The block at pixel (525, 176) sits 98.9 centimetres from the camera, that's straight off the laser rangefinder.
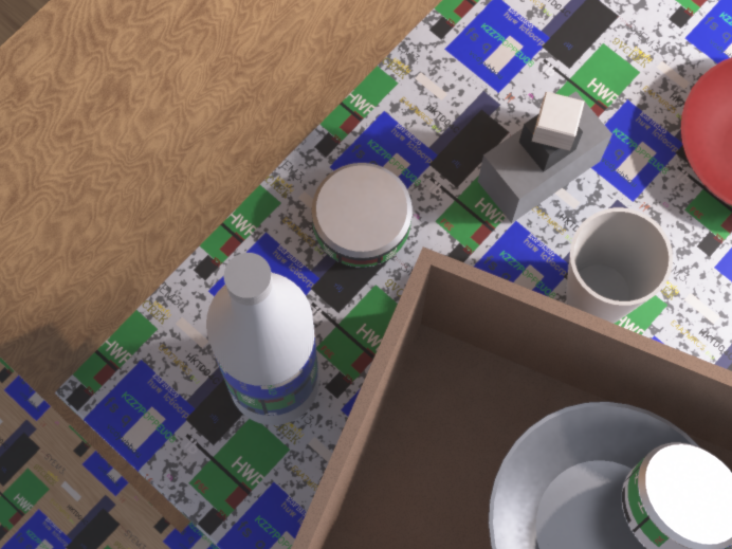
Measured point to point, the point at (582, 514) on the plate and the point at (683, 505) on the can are 7.1 centimetres apart.
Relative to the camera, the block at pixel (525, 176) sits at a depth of 98.9 centimetres.
